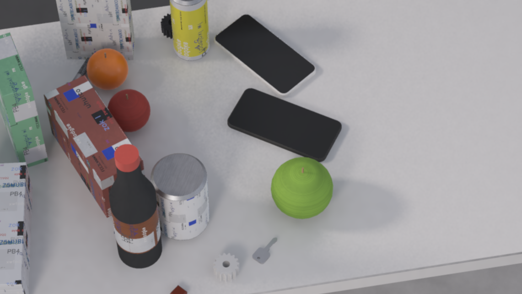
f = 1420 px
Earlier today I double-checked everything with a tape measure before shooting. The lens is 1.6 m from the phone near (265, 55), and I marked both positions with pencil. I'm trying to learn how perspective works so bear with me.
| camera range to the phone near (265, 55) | 1.6 m |
